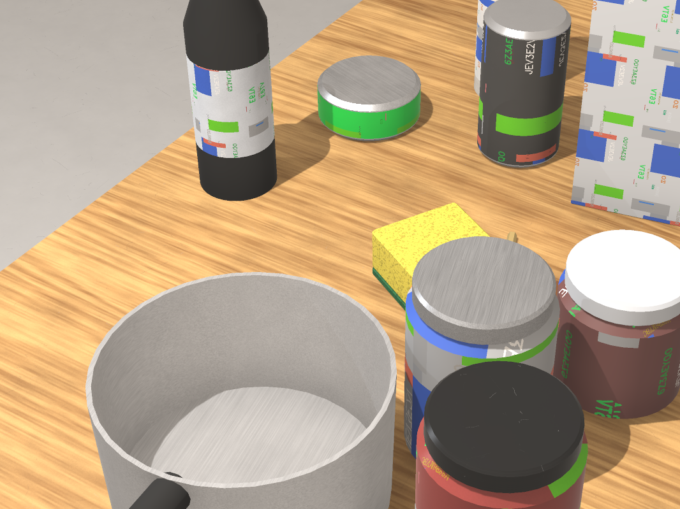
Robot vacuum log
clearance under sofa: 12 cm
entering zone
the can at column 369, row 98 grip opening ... 8.3 cm.
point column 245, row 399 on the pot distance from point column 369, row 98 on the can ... 31.8 cm.
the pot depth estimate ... 83.7 cm.
